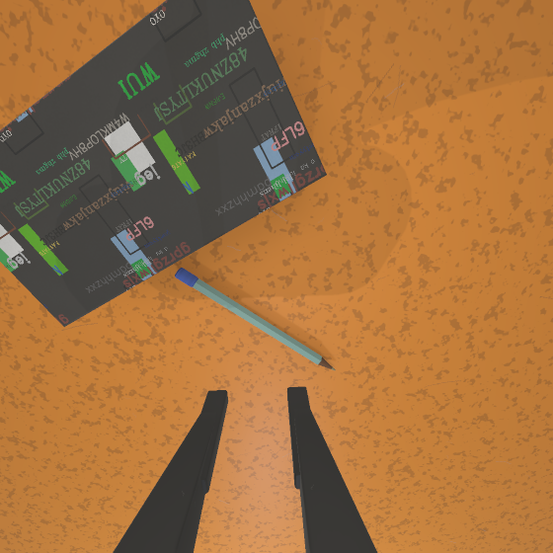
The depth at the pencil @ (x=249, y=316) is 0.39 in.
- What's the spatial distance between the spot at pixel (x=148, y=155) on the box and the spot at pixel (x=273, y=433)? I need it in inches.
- approx. 9.6 in
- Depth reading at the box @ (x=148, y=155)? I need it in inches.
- approx. 3.9 in
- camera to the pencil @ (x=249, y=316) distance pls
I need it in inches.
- I think there's been a mix-up: it looks like 7 in, not 0.39 in.
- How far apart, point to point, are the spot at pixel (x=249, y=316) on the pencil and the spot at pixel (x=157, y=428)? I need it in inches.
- approx. 6 in
